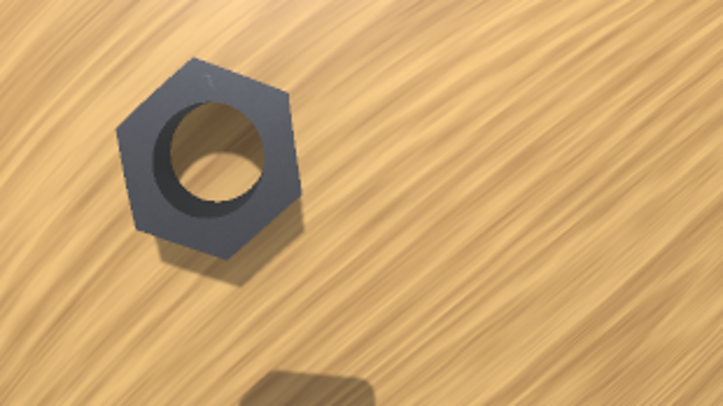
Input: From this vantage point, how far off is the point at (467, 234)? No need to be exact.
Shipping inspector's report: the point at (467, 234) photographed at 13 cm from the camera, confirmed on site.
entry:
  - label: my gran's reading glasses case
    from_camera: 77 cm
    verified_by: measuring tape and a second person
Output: 13 cm
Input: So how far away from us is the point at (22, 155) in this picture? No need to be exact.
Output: 11 cm
